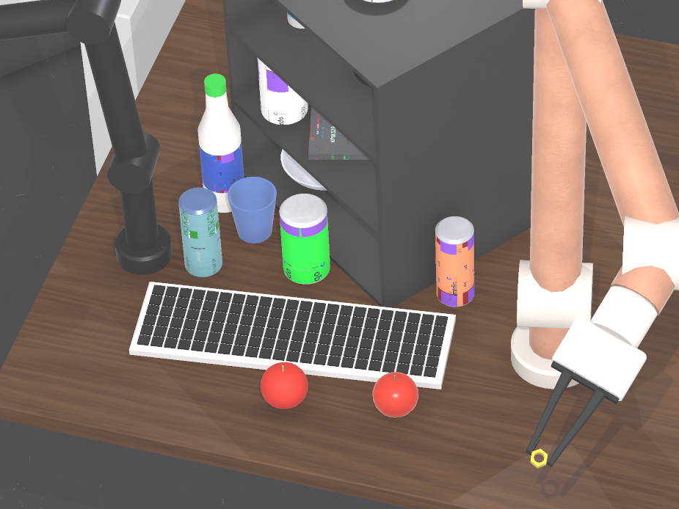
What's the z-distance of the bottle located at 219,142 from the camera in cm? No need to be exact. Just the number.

465

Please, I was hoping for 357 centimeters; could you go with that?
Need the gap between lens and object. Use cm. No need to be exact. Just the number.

465

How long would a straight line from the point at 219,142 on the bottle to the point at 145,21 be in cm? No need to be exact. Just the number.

125

